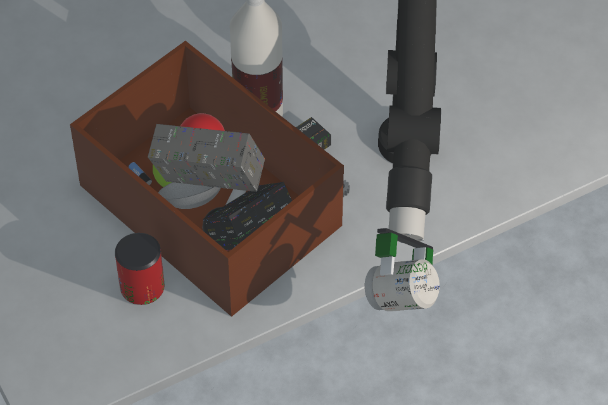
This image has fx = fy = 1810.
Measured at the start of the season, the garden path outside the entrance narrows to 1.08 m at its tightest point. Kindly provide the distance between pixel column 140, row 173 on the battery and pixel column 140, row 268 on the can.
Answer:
0.28 m
